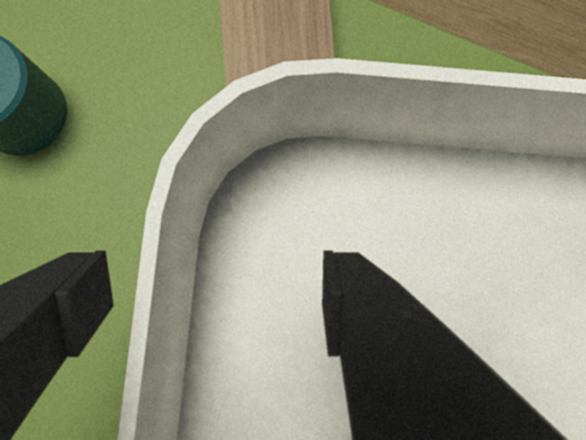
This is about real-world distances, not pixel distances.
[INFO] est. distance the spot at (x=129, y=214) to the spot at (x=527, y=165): 147 mm
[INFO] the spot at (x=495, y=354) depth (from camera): 165 mm
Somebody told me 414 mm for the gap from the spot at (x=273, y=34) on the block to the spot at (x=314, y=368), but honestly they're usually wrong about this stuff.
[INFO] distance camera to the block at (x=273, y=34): 158 mm
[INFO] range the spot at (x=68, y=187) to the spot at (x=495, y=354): 163 mm
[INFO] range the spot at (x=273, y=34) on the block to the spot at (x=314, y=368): 113 mm
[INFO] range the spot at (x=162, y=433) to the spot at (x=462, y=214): 122 mm
